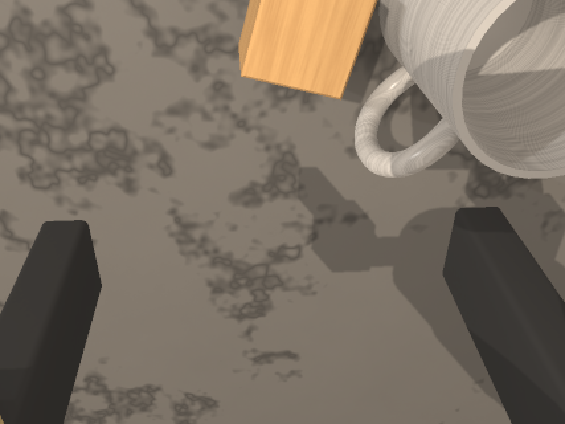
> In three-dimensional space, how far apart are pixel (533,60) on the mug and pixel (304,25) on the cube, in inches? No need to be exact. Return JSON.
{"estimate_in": 4}
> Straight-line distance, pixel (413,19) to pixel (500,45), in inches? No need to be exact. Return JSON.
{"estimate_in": 3}
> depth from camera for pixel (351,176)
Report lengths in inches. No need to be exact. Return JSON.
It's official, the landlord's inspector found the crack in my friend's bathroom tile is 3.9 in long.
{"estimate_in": 12}
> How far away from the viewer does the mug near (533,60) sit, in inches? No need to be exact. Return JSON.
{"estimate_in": 10}
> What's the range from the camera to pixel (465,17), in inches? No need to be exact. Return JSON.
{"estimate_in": 7}
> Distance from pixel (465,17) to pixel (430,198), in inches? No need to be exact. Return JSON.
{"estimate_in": 6}
